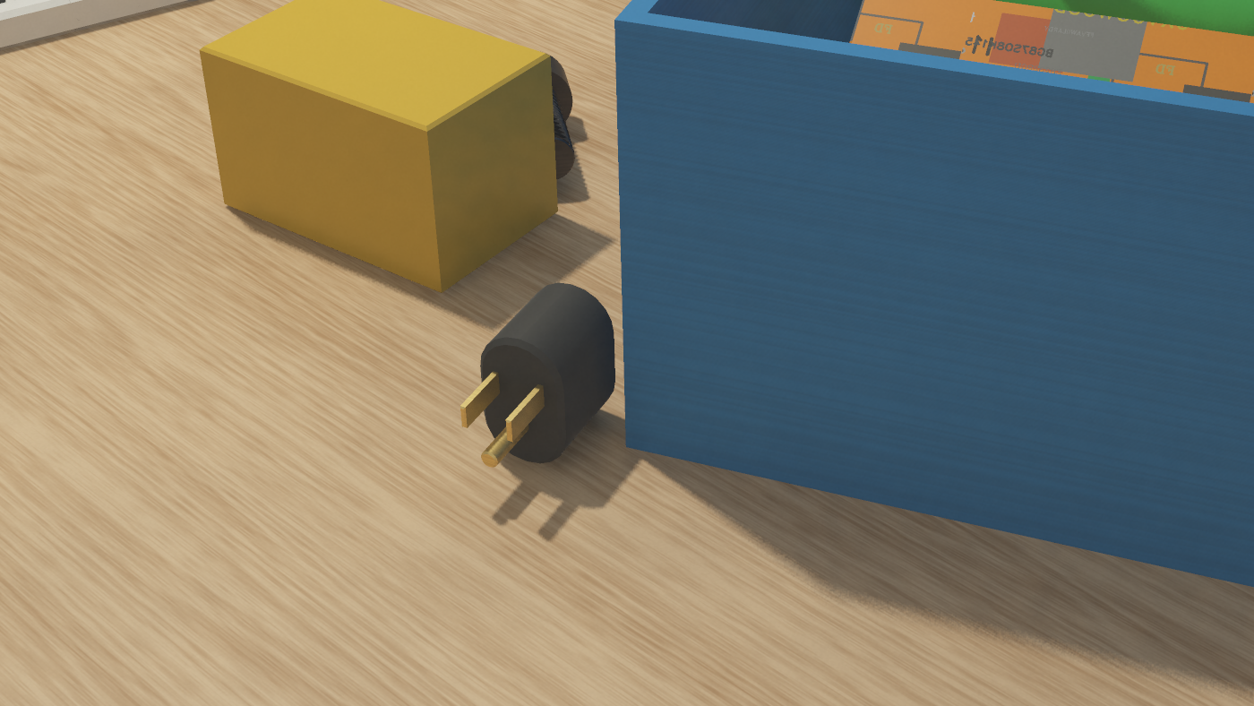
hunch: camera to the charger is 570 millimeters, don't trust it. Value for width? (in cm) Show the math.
Distance from the camera: about 49.1 cm
Endpoints: (493, 435), (603, 306)
Apparent size = sqrt((603 - 493)^2 + (435 - 306)^2) = 170 px
Focal length: about 1940 px
Actual size = distance from the camera * apparent size / focal length = 49.1 * 170 / 1940 = 4.3 cm
